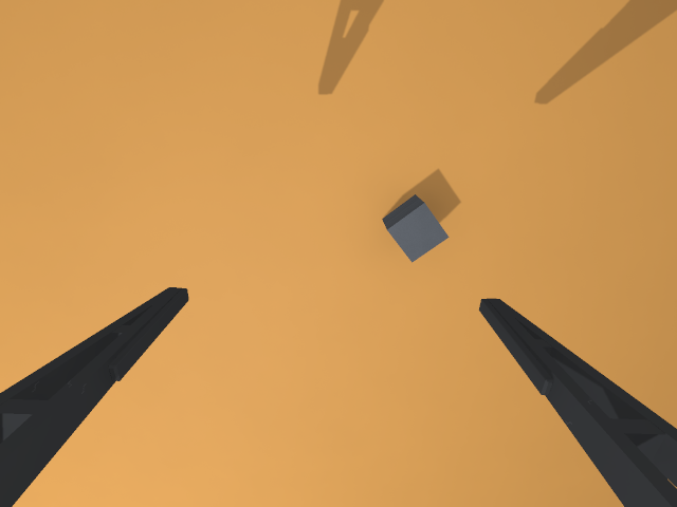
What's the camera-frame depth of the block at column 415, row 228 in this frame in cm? 19.1
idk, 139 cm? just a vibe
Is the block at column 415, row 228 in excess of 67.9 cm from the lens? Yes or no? no
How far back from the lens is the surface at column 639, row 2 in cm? 17.4
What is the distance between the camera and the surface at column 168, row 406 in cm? 27.2
